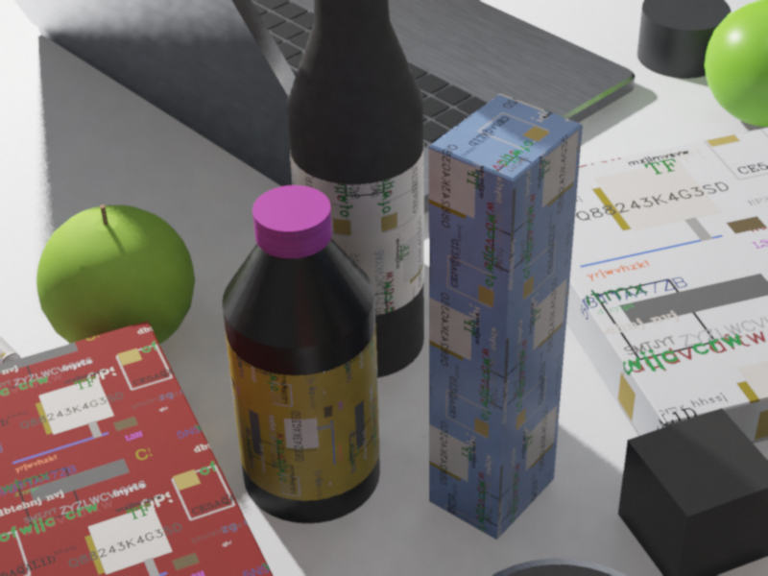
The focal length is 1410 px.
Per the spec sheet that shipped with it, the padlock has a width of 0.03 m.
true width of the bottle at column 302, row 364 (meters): 0.06
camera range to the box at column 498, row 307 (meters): 0.52
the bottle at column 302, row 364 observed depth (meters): 0.55
